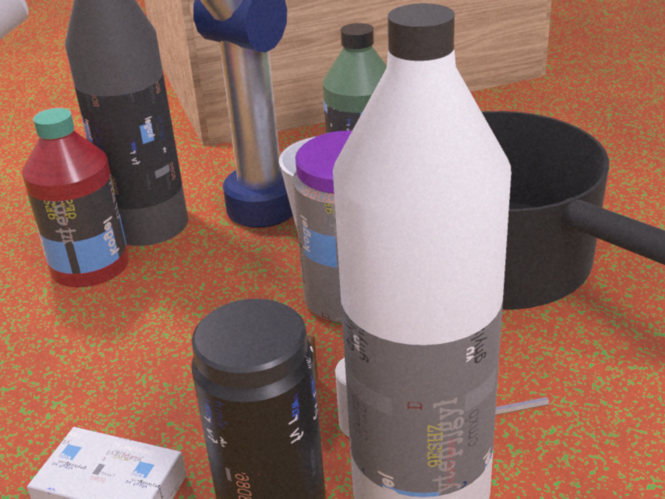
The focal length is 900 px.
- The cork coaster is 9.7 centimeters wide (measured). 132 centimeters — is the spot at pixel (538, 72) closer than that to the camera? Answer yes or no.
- Yes.
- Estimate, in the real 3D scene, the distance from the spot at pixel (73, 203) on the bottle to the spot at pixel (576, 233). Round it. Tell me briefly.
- Straight line: 40 centimeters.
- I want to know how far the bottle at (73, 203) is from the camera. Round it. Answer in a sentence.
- The depth is 73 centimeters.
